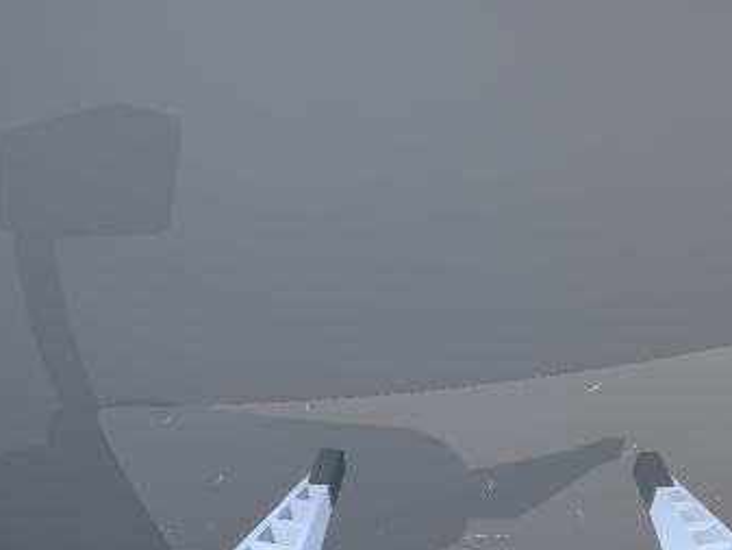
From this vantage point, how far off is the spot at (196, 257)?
About 14.5 cm from the camera.

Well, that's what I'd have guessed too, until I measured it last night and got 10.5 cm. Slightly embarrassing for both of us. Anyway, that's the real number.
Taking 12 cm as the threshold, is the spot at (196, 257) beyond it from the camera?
No.

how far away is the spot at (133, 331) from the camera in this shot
11.6 cm from the camera.

